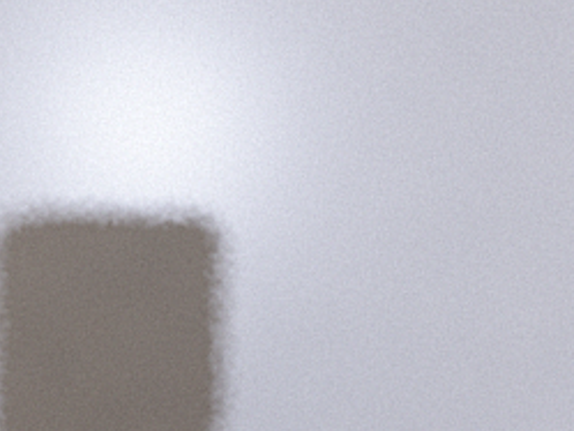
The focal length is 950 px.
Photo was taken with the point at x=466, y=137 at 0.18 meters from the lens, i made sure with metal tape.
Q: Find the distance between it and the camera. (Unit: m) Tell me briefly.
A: The camera is 0.18 meters from the point at x=466, y=137.
